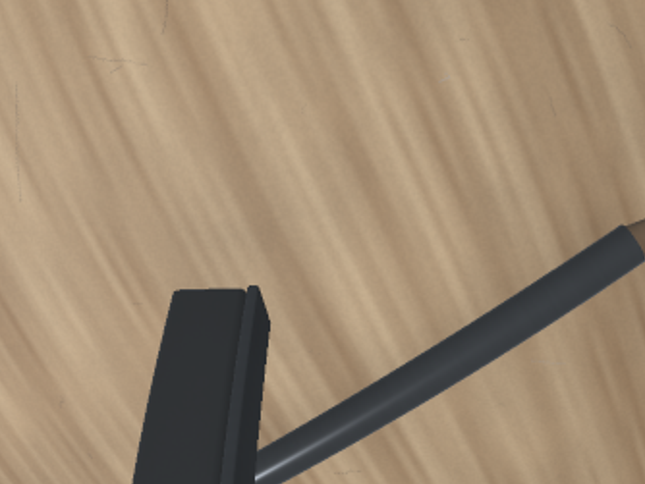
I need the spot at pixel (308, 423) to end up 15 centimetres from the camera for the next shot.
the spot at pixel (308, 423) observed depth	13.1 centimetres
